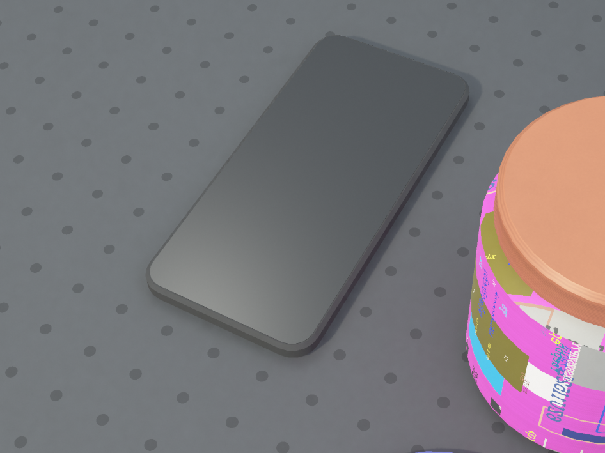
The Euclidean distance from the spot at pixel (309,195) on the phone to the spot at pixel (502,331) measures 124 millimetres.
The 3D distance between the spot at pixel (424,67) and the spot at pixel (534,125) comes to 146 millimetres.
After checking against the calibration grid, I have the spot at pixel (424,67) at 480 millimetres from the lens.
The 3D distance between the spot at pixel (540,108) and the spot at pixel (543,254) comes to 176 millimetres.
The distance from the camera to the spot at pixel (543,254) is 311 millimetres.
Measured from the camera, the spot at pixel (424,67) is 480 millimetres away.
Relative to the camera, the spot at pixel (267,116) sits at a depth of 468 millimetres.
